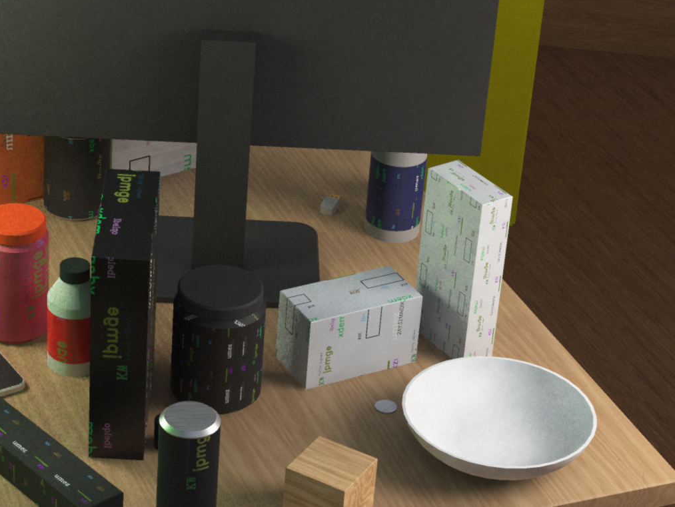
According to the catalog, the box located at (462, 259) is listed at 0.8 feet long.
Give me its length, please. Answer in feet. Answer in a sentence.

The overall length of the box located at (462, 259) works out to 0.8 feet.

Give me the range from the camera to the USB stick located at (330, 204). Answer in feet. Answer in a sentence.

The camera depth at the USB stick located at (330, 204) is 9.7 feet.

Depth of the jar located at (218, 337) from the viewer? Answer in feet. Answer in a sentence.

The distance from the camera to the jar located at (218, 337) is 8.1 feet.

